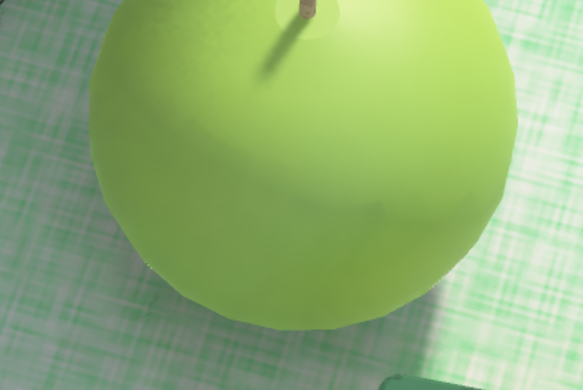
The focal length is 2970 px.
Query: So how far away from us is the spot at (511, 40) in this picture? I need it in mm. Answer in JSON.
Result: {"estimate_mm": 507}
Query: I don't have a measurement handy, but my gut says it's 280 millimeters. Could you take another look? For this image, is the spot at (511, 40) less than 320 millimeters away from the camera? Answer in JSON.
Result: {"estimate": false}
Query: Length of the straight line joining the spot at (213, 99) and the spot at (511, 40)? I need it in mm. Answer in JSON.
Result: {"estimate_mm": 89}
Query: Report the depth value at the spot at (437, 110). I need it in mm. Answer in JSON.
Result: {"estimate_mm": 437}
